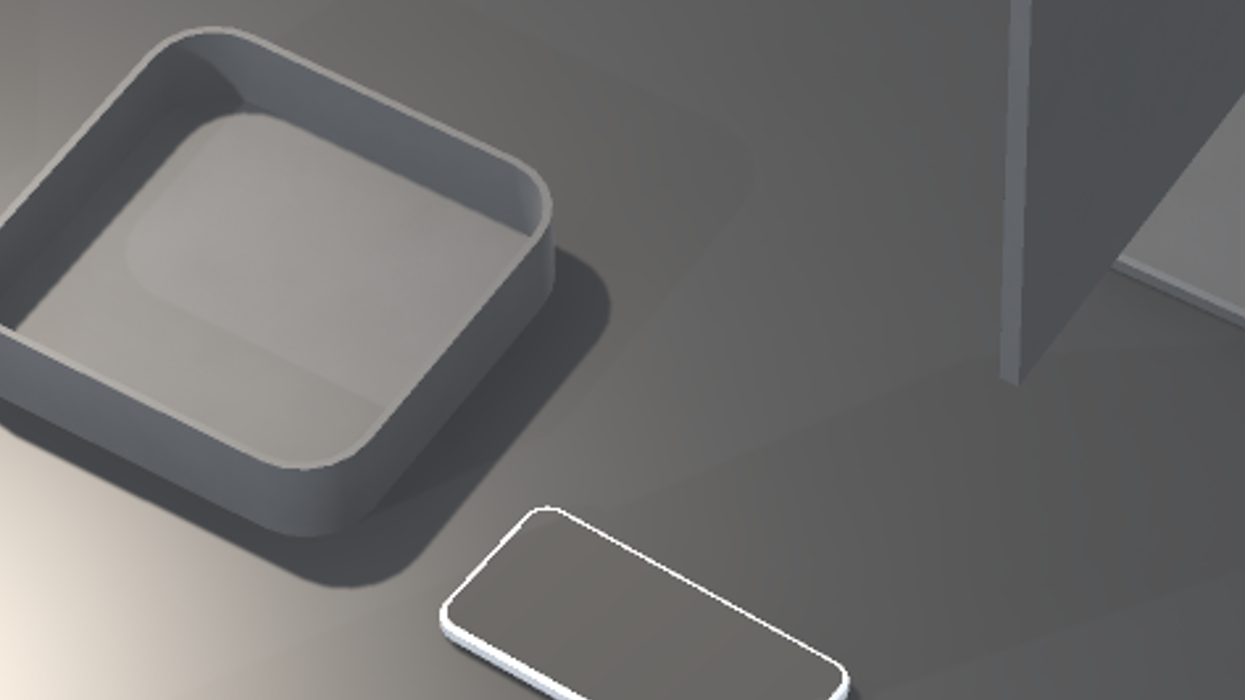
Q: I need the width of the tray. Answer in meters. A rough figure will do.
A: 0.2
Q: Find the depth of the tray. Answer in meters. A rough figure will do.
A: 3.1
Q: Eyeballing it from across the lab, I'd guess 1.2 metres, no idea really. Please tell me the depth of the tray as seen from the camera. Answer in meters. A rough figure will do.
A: 3.1
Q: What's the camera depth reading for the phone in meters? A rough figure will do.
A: 3
